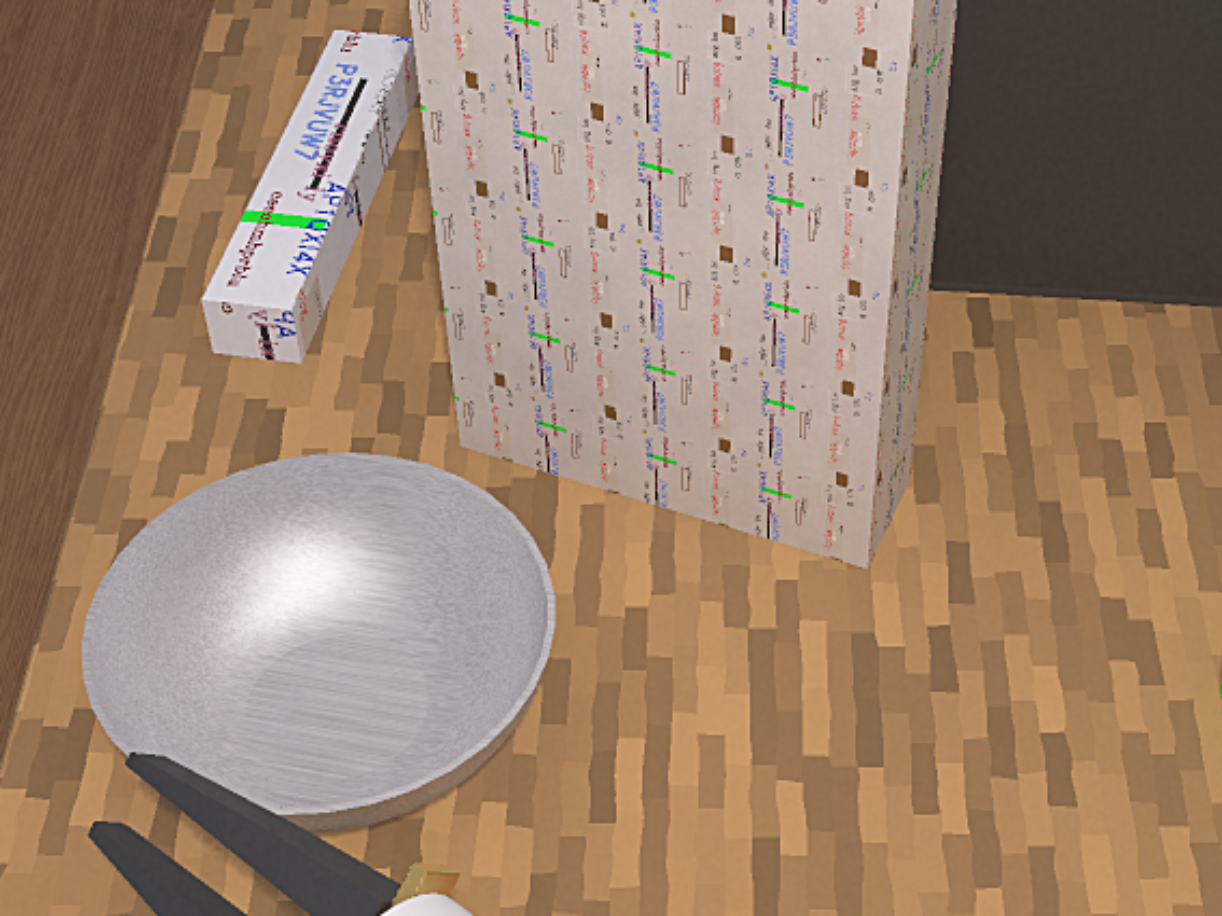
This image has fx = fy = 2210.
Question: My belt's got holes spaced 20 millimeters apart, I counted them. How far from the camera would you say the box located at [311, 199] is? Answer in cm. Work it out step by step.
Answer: True size ≈ 5.2 cm
Edge pixels: (263, 173), (362, 216)
Size in pixels = √((362 − 263)² + (216 − 173)²) = 108 px
Distance = focal length × true size / size in pixels = 2210 × 5.2 / 108 = 106.4 cm
